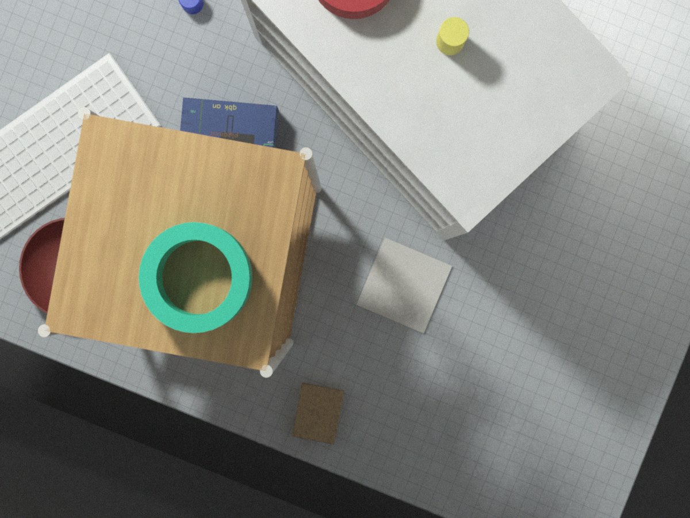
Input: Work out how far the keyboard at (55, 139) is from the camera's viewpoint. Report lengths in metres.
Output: The camera is 2.08 meters from the keyboard at (55, 139).
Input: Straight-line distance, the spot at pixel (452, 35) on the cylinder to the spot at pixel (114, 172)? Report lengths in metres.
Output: That's roughly 0.42 meters.
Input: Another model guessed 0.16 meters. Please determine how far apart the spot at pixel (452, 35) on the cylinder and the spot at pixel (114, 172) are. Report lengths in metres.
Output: I'd say 0.42 meters.
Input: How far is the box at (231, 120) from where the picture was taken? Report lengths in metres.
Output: About 2.03 meters from the camera.
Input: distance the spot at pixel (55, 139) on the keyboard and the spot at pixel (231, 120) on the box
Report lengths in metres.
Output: Around 0.27 meters, point to point.
